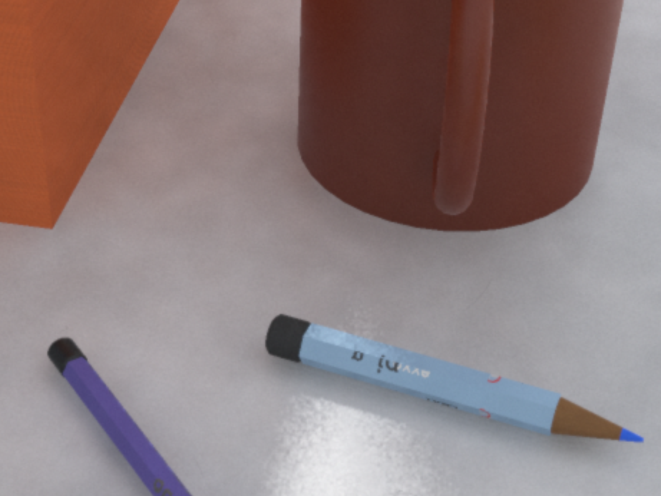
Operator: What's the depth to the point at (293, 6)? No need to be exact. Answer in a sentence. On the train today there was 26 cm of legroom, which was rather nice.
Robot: In camera coordinates, the point at (293, 6) has a depth of 49 cm.
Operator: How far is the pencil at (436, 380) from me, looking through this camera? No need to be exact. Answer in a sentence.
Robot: The camera is separated from the pencil at (436, 380) by 32 cm.
